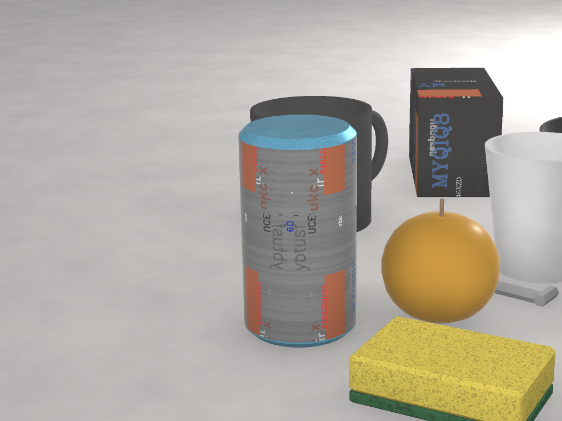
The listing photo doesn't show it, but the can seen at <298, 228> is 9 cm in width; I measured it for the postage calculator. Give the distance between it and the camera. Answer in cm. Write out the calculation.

Physical span = 9.0 cm (your figure)
Edge pixels: (241, 231), (356, 231)
Span in pixels = 356 − 241 = 115 px
Focal length ≈ 1070 px
Depth = focal length × physical span / span in pixels = 1070 × 9.0 / 115 = 83.7 cm
